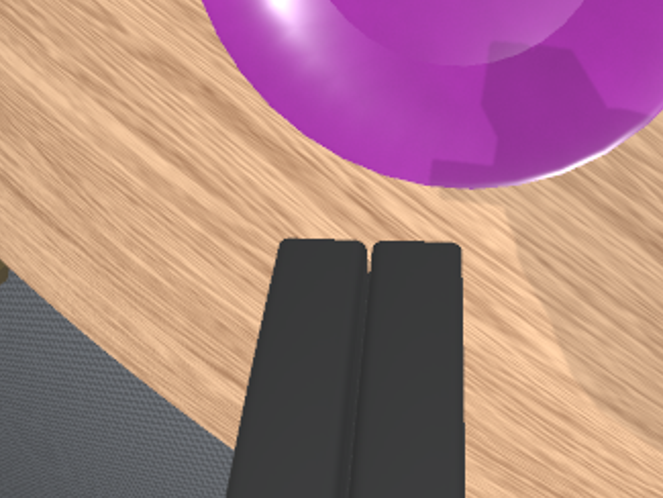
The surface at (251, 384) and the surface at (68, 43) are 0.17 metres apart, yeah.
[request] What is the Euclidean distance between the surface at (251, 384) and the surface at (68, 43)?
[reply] Straight line: 0.17 metres.
